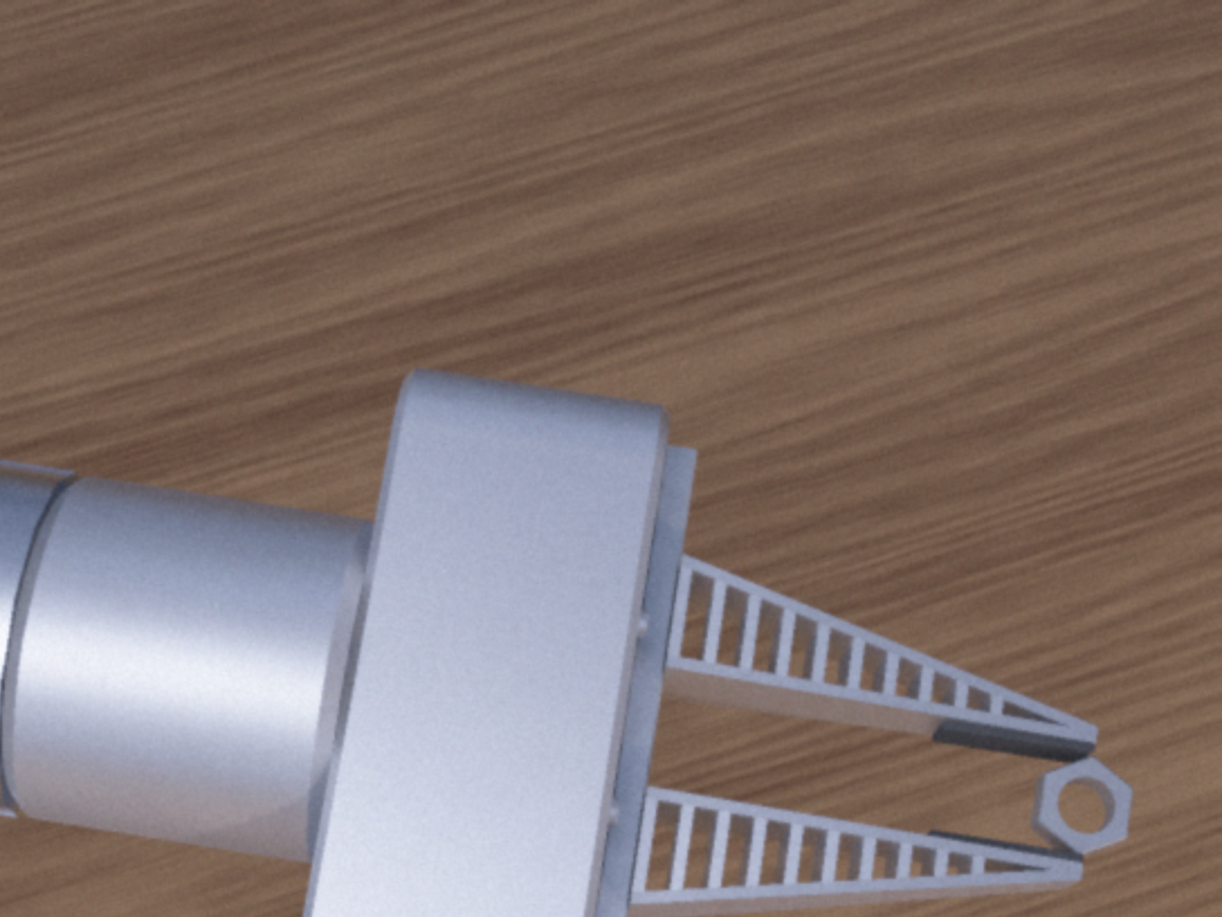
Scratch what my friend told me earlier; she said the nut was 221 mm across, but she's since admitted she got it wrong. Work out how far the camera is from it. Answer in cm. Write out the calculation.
Physical size: about 1.7 cm
Endpoints: (1034, 798), (1127, 811)
Apparent size = sqrt((1127 - 1034)^2 + (811 - 798)^2) = 94 px
Focal length: about 2550 px
Distance from the camera = focal length * physical size / apparent size = 2550 * 1.7 / 94 = 46.1 cm
